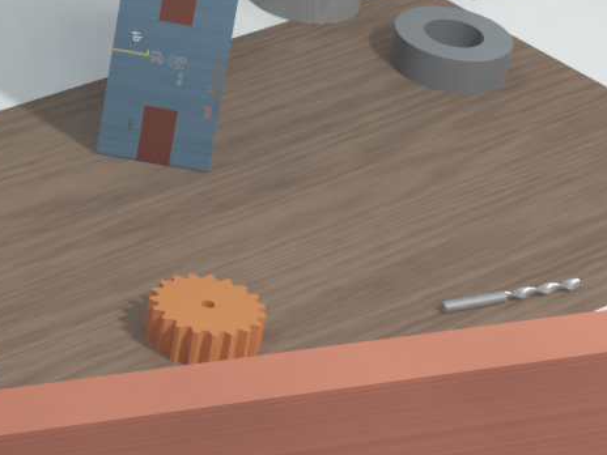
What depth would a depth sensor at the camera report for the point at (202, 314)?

151.2 centimeters.

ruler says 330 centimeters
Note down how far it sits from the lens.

330 centimeters.

